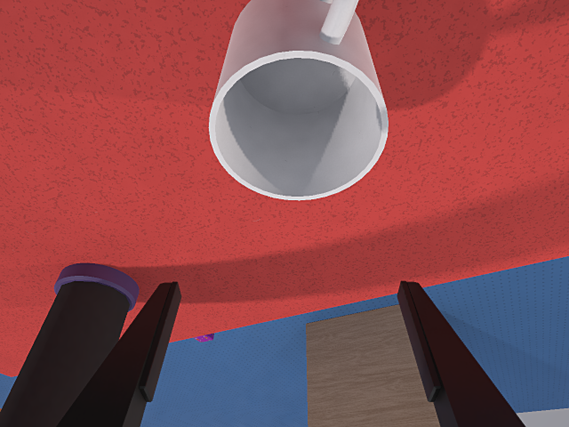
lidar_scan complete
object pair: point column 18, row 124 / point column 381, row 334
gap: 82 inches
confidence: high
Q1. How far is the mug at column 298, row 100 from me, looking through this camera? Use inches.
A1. It's 10.3 inches away.

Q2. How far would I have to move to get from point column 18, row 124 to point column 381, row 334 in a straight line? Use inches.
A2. The answer is 82 inches.

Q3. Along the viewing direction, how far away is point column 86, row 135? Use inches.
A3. That's 11.5 inches.

